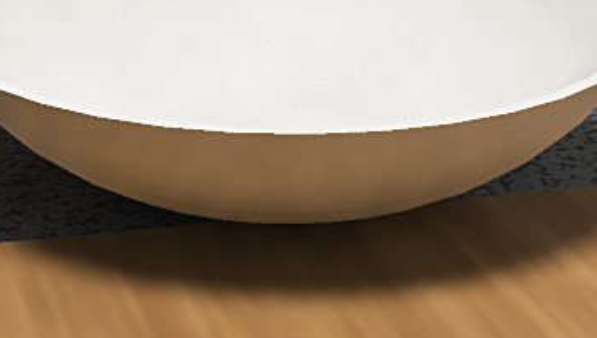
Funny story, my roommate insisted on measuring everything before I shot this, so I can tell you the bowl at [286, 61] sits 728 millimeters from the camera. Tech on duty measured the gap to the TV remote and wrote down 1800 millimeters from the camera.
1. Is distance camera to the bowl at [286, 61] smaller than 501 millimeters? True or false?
false
